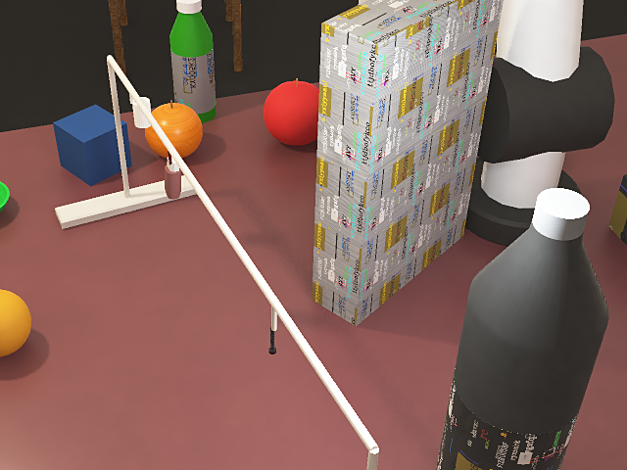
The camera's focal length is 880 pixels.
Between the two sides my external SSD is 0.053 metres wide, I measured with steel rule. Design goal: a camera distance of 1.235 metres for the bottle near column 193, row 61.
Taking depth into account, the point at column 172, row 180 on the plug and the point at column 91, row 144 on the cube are 0.26 metres apart.
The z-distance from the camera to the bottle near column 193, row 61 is 1.101 metres.
